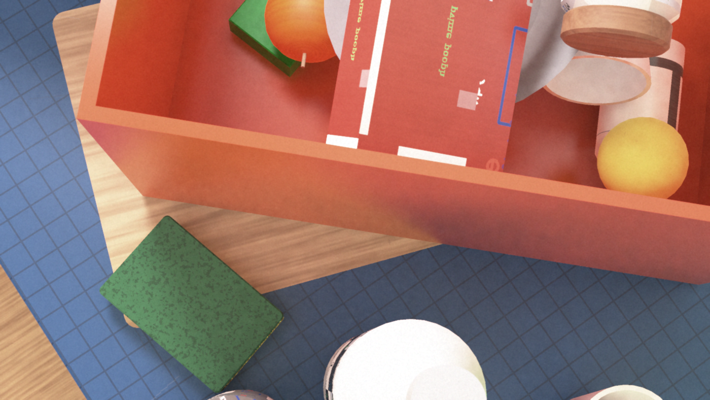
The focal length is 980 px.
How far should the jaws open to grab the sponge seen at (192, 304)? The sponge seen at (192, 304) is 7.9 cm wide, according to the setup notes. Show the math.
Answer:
Real span ≈ 7.9 cm (as stated)
There's nothing to calculate: the width is 7.9 cm.
